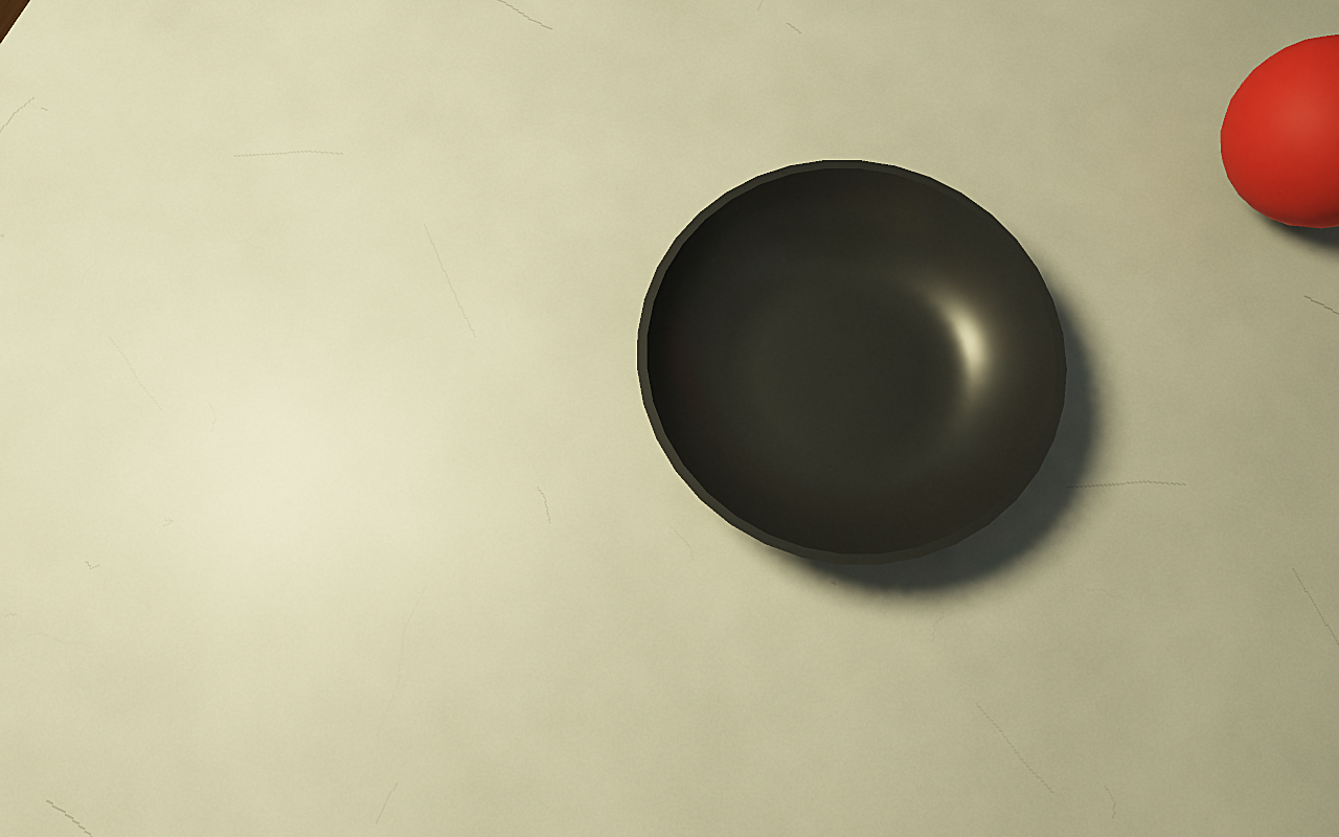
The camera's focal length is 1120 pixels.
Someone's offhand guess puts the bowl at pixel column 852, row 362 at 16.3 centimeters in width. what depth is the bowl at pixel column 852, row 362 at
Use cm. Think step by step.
True size: about 12.9 cm
Endpoints: (637, 362), (1065, 362)
Size in the image = 1065 - 637 = 428 px
Depth = focal length * true size / size in the image = 1120 * 12.9 / 428 = 33.8 cm
